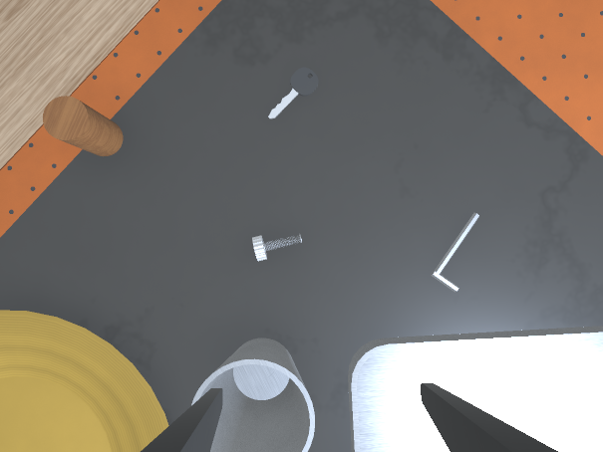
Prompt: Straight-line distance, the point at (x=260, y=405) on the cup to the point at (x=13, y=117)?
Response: 129.7 cm

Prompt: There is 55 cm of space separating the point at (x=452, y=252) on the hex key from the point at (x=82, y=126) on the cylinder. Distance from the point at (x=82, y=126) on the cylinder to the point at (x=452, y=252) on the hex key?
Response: 55 cm

